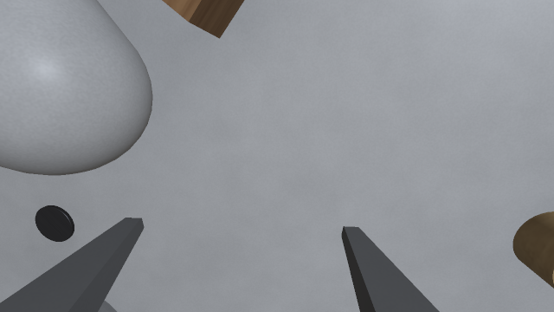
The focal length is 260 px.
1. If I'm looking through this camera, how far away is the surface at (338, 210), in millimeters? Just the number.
123
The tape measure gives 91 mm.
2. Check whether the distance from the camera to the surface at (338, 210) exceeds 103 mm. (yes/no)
no
